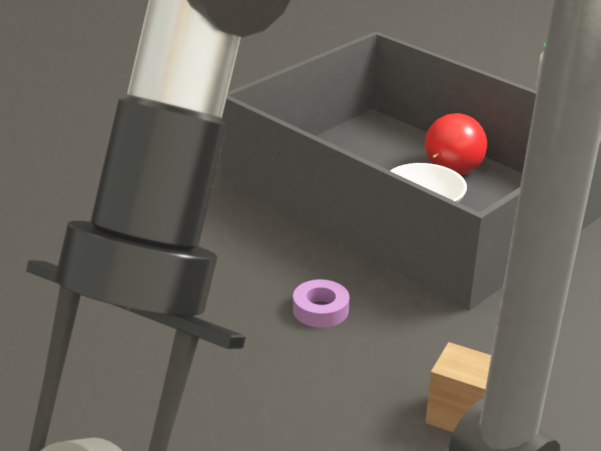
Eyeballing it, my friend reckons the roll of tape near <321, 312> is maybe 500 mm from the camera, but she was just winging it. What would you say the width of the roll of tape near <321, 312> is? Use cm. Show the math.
Depth ~ 111.9 cm
Edge pixels: (293, 303), (348, 303)
Apparent size = 348 - 293 = 55 px
Focal length ~ 1050 px
True size = depth * apparent size / focal length = 111.9 * 55 / 1050 = 5.9 cm
